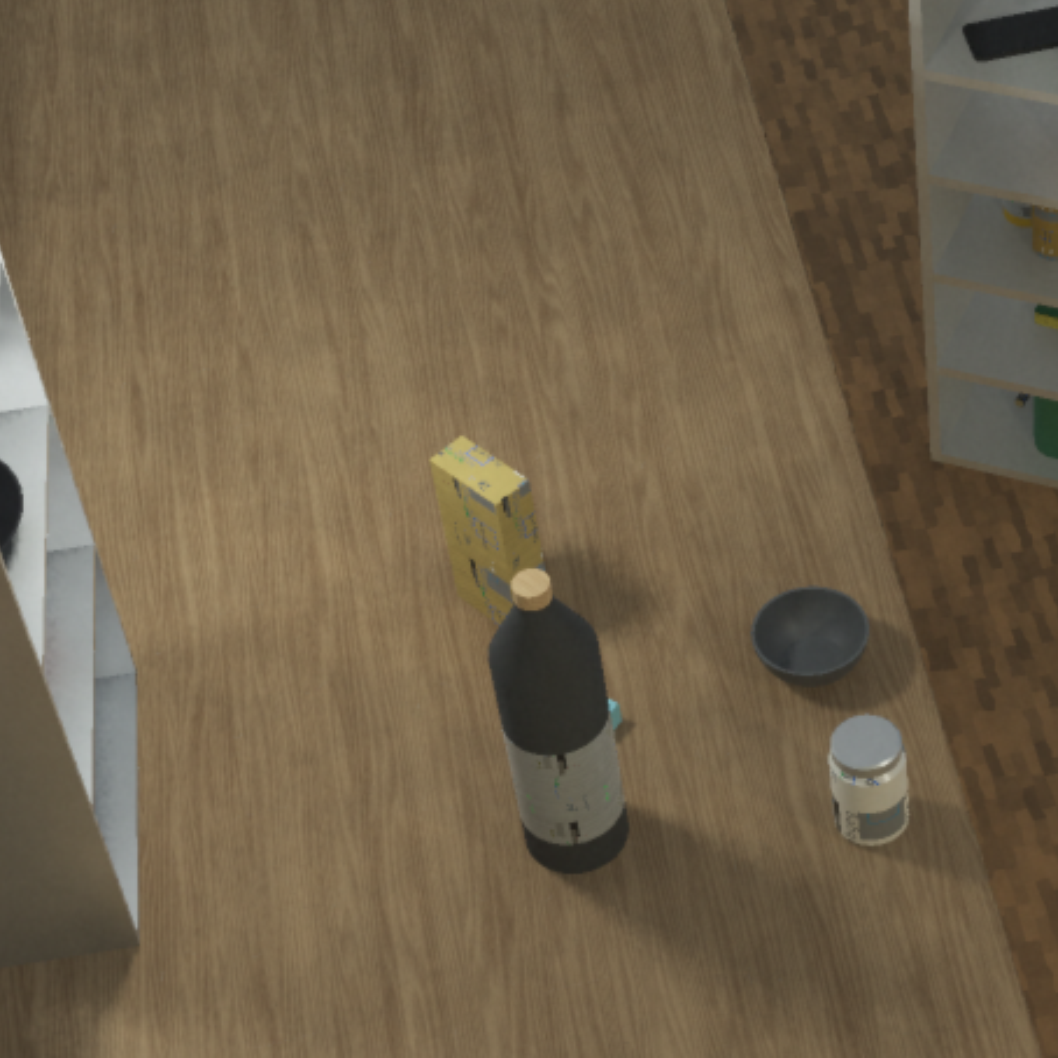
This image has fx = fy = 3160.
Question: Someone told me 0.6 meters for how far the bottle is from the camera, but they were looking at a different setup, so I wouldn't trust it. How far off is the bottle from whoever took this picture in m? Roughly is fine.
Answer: About 2.5 meters.

